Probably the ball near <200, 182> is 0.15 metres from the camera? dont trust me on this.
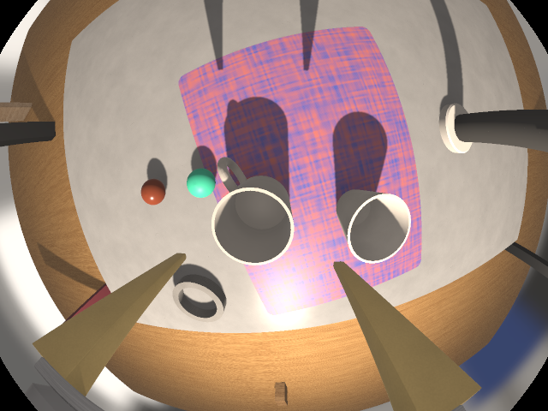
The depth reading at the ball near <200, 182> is 0.23 metres.
